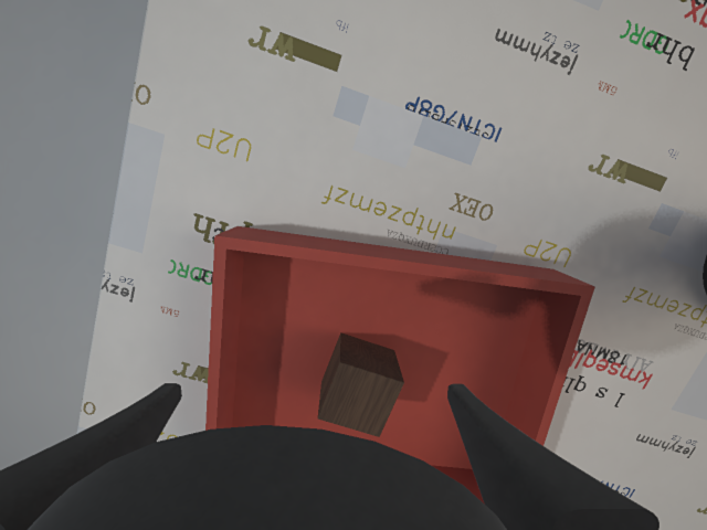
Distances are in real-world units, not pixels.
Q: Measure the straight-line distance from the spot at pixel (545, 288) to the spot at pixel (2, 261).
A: About 56.2 inches.
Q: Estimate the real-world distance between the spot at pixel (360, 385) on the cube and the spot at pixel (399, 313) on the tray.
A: About 2.4 inches.
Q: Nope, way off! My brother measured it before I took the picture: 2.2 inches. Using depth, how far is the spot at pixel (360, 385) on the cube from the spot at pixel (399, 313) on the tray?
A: 2.2 inches.
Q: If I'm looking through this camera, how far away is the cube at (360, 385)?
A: About 7.7 inches.
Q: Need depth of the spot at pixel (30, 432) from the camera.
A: About 42.7 inches.
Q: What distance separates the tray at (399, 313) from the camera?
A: About 9 inches.
